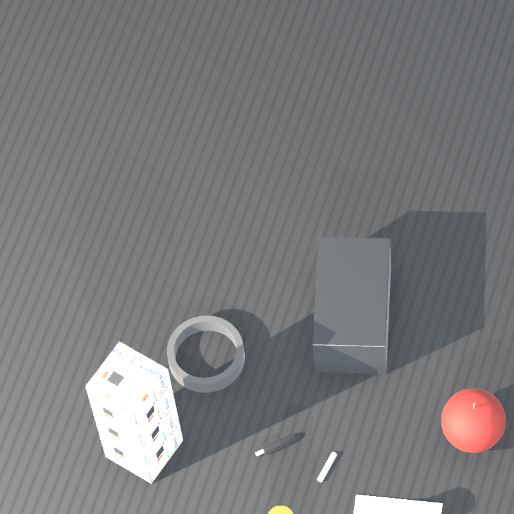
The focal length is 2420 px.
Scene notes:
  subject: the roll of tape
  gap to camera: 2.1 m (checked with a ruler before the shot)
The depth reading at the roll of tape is 2.1 m.
